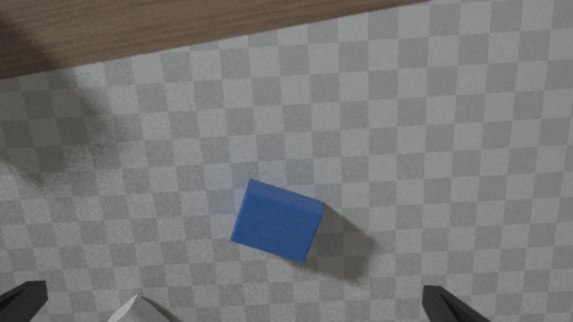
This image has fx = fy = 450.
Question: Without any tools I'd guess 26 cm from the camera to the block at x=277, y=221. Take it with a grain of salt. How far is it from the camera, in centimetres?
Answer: 13.7

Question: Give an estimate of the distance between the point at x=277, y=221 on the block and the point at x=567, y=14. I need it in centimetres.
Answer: 10.5

